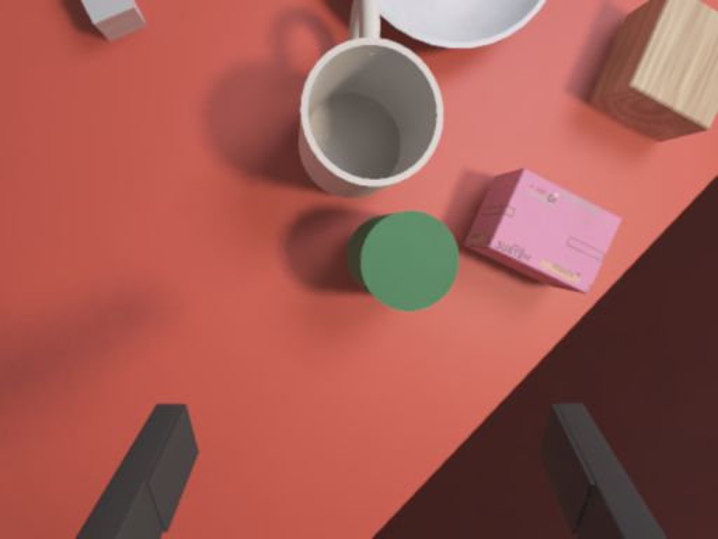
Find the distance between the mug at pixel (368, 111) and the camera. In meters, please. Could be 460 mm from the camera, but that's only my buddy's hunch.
0.279 m.

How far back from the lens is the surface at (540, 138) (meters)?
0.301 m.

